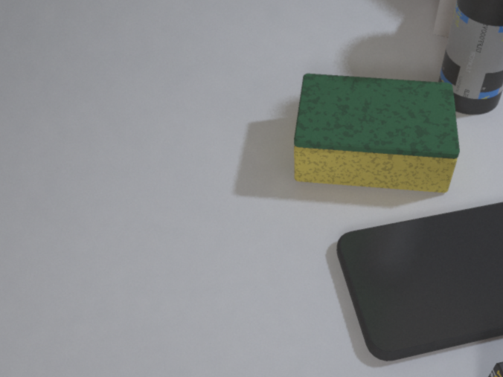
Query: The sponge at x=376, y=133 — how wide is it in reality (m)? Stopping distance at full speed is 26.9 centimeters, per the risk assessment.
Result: 0.094
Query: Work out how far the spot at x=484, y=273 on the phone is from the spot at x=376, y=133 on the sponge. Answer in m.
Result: 0.097
